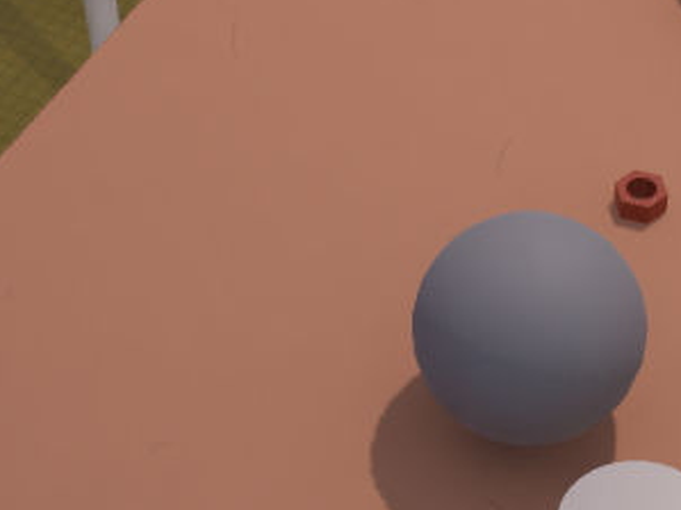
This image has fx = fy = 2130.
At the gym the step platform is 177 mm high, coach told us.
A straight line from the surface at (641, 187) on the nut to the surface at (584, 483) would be 205 mm long.
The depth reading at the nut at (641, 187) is 582 mm.
